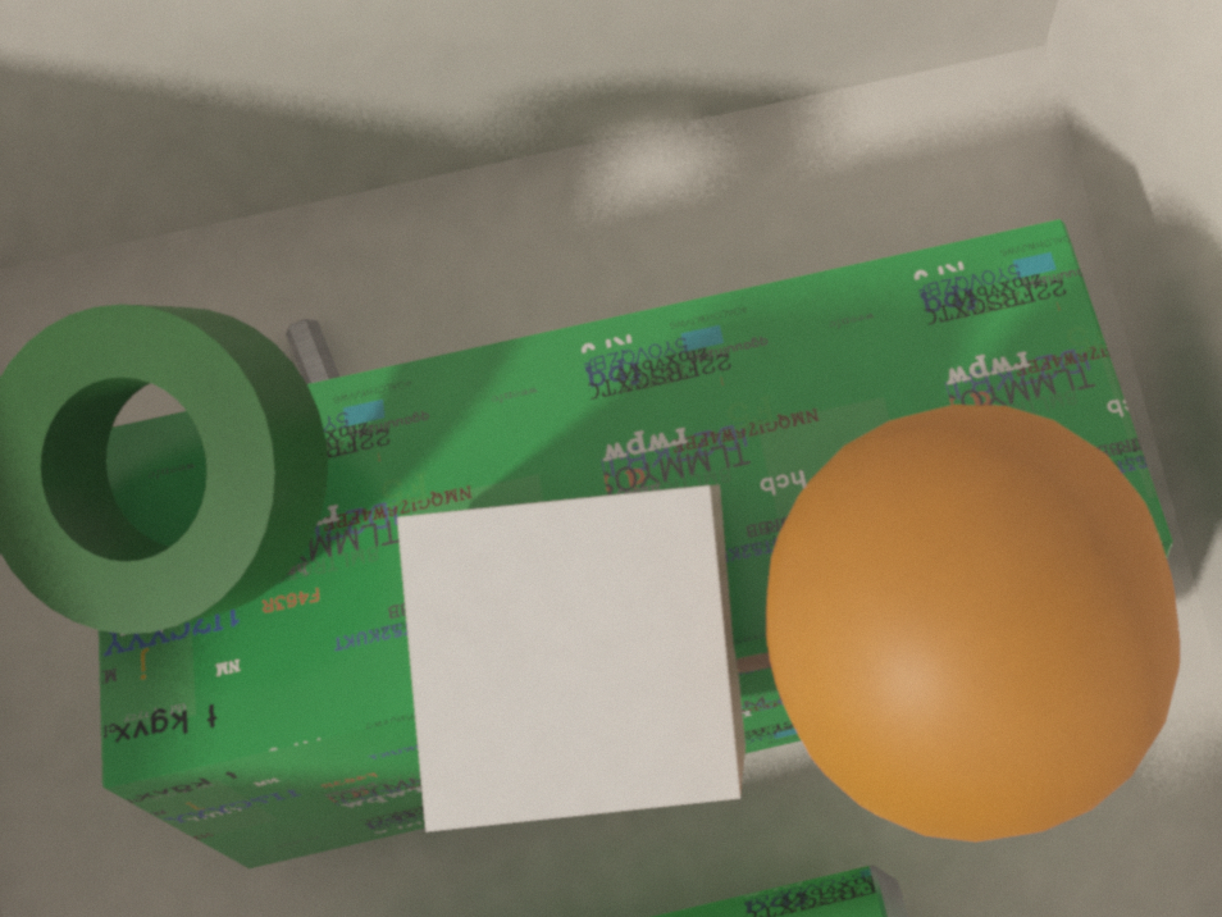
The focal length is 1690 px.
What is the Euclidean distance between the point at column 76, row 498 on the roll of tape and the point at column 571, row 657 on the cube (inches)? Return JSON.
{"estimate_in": 4.1}

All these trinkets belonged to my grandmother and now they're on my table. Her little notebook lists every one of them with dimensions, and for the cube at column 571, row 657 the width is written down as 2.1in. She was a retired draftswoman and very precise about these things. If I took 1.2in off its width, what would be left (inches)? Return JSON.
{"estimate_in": 0.9}

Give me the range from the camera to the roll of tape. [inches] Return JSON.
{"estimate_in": 12.6}

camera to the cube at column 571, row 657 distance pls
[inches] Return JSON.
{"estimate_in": 11.1}

